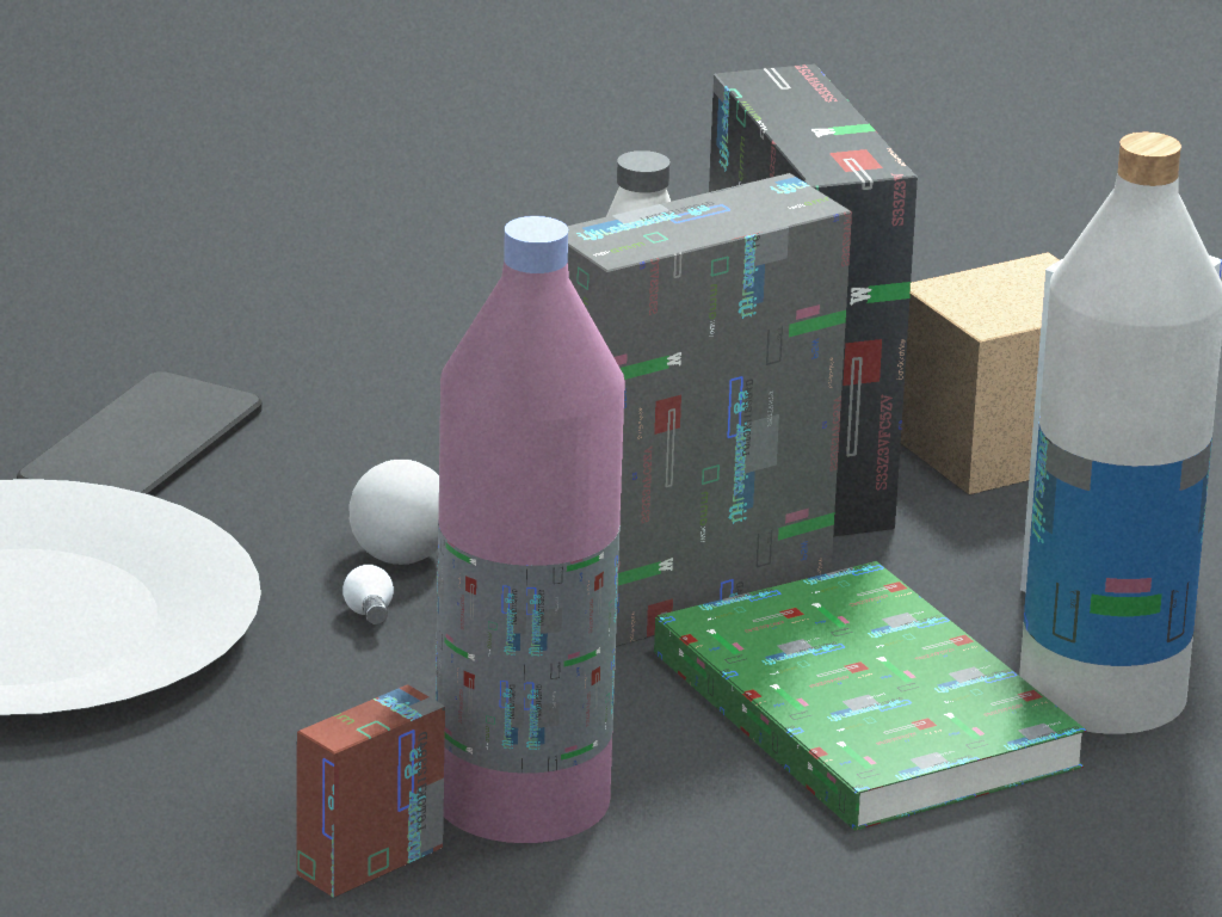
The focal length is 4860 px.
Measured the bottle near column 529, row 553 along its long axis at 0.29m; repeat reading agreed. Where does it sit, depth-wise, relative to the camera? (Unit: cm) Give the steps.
True size ≈ 29.0 cm (as stated)
Edge pixels: (523, 842), (535, 217)
Apparent size = √((535 - 523)² + (842 - 217)²) = 625 px
Distance = focal length × true size / apparent size = 4860 × 29.0 / 625 = 225.5 cm
